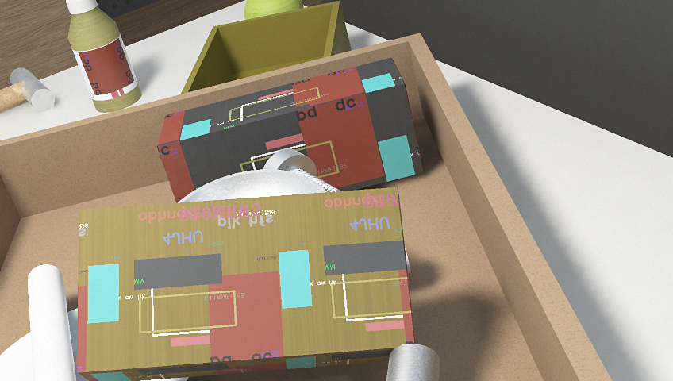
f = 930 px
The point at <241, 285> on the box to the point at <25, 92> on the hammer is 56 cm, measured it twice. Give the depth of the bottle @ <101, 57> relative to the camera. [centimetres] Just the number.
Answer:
81
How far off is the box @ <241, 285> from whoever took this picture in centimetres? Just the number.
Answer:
41
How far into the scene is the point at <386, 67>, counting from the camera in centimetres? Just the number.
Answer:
61
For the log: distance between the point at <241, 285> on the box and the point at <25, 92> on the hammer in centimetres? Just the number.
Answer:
56
